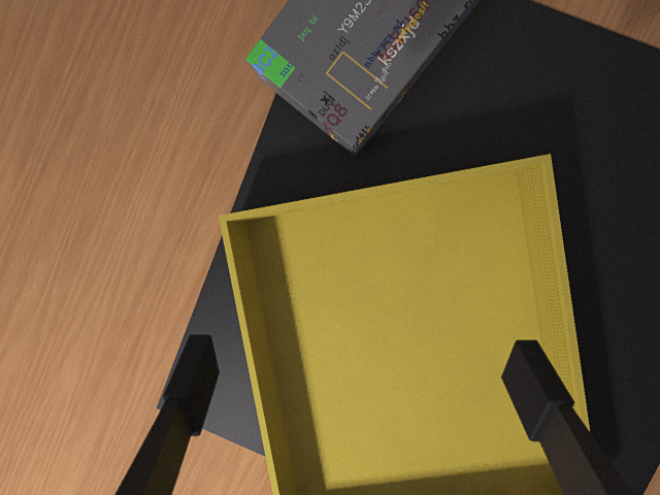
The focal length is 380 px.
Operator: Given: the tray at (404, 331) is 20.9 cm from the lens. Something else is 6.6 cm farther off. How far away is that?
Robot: It works out to 27.5 cm.
